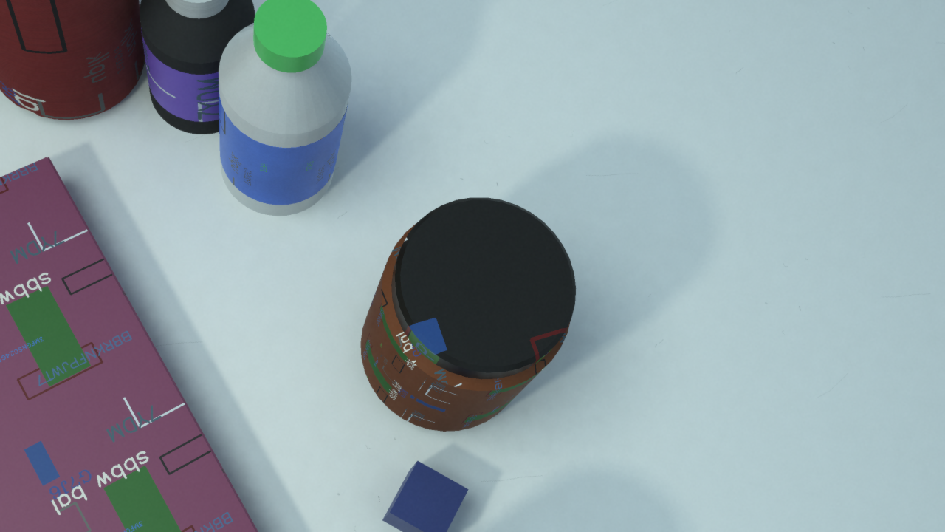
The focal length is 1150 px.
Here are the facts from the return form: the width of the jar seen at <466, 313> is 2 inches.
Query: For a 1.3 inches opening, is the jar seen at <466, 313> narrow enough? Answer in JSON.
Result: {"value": false}
